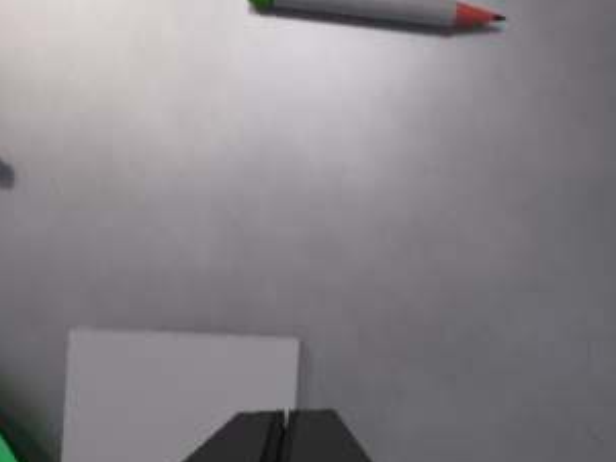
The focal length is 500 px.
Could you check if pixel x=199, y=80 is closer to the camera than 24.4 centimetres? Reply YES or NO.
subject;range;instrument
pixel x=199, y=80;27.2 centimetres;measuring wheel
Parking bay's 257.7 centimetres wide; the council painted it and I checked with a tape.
NO.

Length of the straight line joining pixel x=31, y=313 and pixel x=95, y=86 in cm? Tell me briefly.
12.2 centimetres

